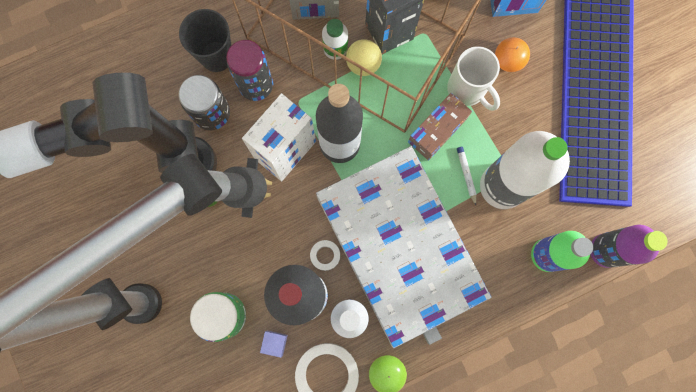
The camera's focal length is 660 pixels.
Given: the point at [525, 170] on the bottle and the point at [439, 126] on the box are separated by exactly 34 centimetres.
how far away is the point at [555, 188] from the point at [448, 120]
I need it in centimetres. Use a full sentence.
From the point at [448, 120] to the point at [555, 188] it is 32.7 centimetres.

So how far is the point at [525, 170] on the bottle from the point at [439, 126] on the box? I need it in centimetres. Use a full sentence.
In the real scene, the point at [525, 170] on the bottle and the point at [439, 126] on the box are separated by 34 centimetres, point to point.

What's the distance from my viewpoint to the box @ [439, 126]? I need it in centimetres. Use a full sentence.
The camera sees the box @ [439, 126] at a depth of 161.8 centimetres.

